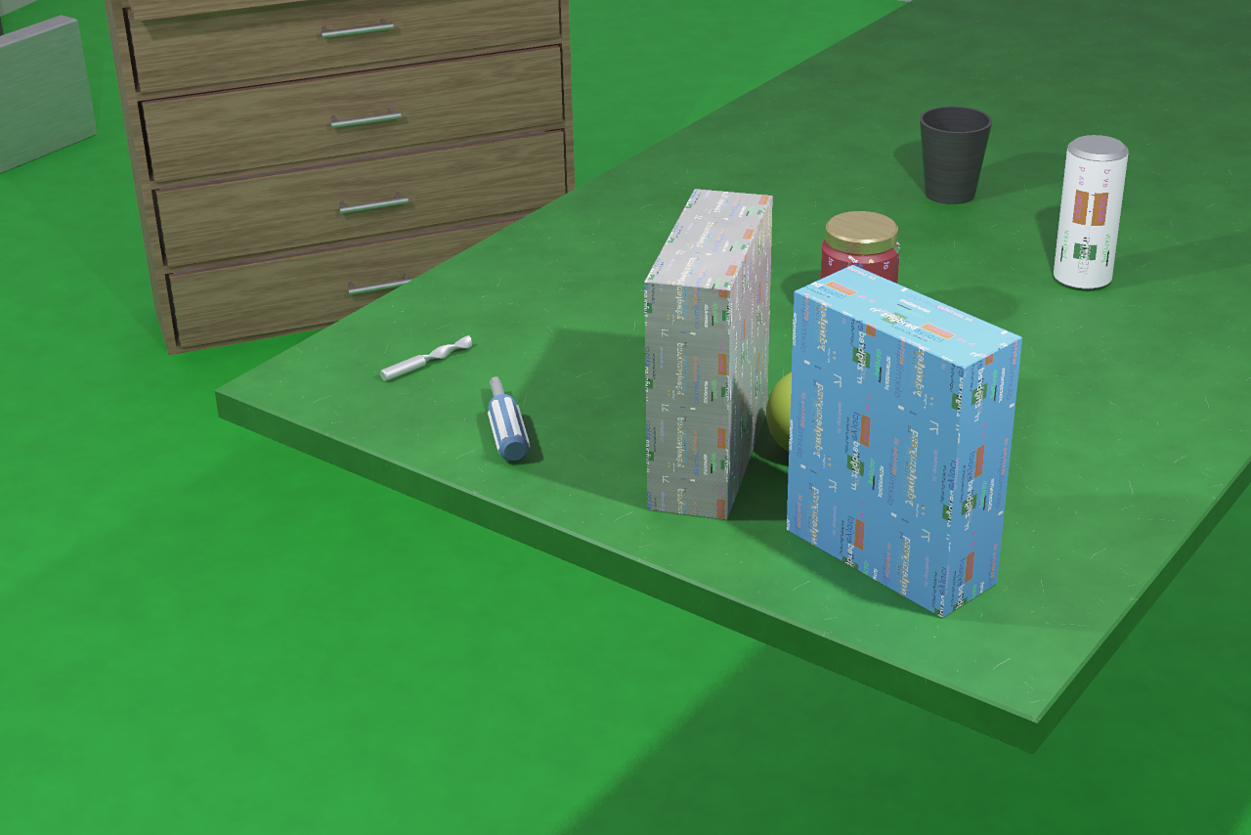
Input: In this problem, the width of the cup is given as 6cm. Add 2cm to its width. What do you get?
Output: It works out to 8cm.
